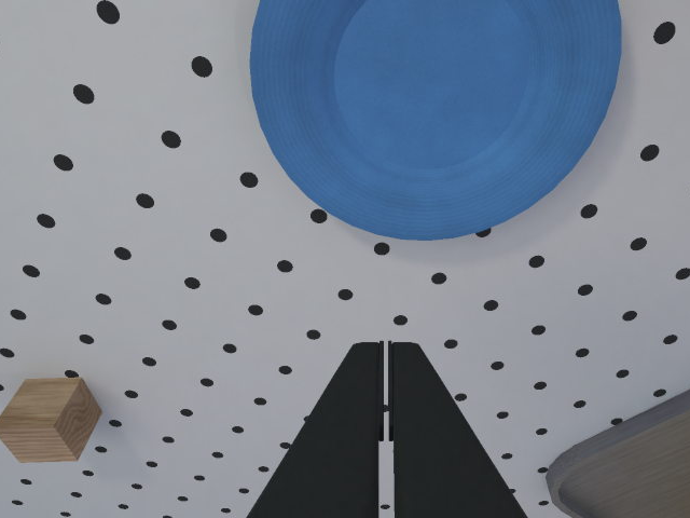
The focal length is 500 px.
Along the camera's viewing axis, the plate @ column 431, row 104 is 8.3 in out.
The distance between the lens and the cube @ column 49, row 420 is 12.2 in.
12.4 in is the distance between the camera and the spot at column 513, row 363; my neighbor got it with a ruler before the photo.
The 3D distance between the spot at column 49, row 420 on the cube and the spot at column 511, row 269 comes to 11.2 in.
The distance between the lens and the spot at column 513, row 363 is 12.4 in.
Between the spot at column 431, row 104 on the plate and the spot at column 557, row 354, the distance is 7.4 in.
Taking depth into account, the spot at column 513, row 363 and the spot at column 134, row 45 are 10.6 in apart.
